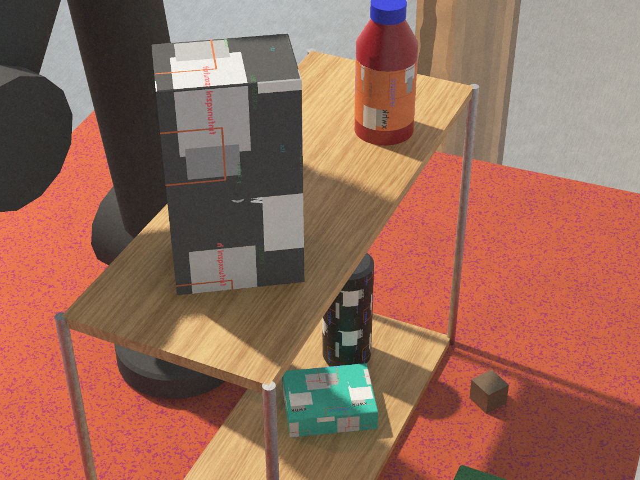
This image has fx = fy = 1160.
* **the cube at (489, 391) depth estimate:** 119.6 centimeters
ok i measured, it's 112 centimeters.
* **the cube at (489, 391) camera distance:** 112 centimeters
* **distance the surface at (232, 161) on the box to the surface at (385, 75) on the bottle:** 21.5 centimeters
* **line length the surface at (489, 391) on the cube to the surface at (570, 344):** 13.7 centimeters
